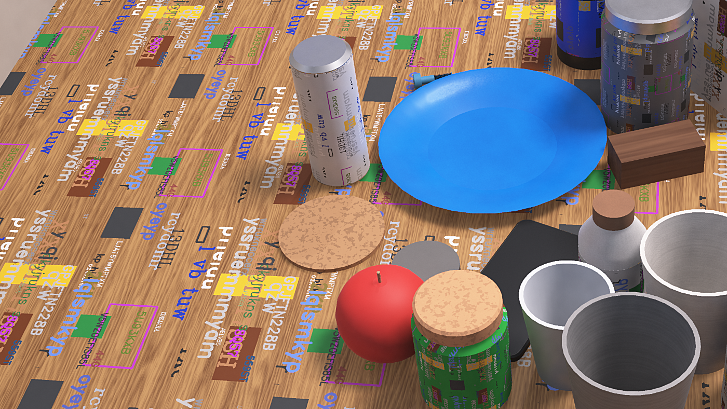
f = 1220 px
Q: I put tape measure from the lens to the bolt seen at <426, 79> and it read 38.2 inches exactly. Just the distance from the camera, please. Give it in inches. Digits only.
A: 38.2
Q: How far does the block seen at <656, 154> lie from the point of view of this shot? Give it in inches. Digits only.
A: 33.3
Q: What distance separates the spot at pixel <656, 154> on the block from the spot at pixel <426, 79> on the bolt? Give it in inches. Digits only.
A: 8.2
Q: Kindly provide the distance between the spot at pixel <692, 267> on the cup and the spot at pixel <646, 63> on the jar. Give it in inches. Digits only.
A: 6.6
